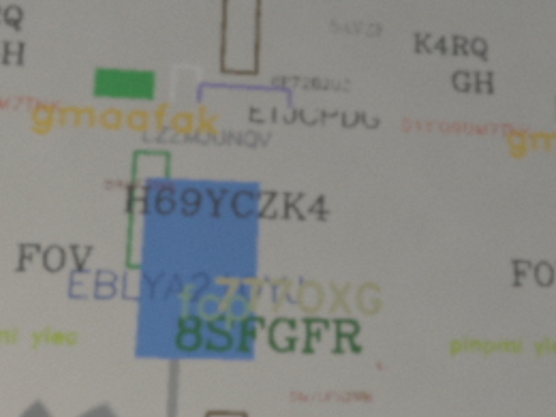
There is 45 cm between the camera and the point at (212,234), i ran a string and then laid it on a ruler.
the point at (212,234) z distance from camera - 45 cm
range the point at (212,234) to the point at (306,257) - 4.3 cm
